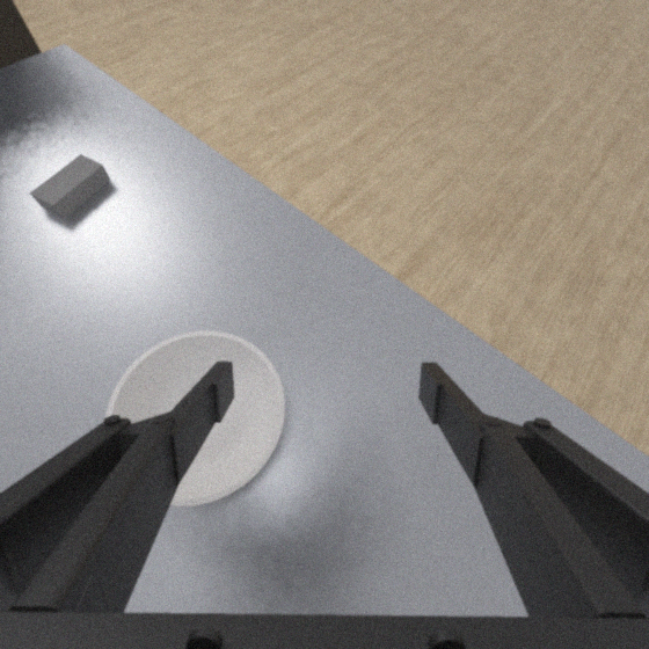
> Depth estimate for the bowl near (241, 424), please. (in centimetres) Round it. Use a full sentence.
The camera is separated from the bowl near (241, 424) by 22 centimeters.
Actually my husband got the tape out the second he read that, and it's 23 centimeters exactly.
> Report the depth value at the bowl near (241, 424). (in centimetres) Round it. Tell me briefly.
The camera depth at the bowl near (241, 424) is 23 centimeters.
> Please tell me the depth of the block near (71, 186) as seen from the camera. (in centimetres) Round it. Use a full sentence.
In camera coordinates, the block near (71, 186) has a depth of 29 centimeters.
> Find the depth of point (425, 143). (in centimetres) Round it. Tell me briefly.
The distance from the camera to point (425, 143) is 138 centimeters.
